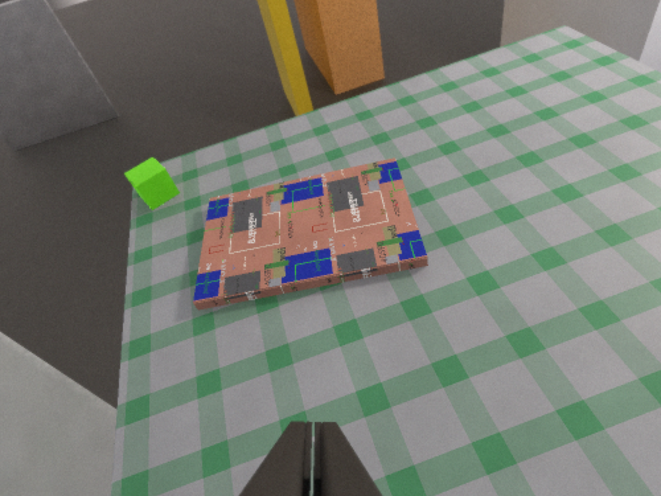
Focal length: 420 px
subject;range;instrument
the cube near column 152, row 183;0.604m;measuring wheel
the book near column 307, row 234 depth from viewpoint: 0.508m
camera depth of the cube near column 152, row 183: 0.604m
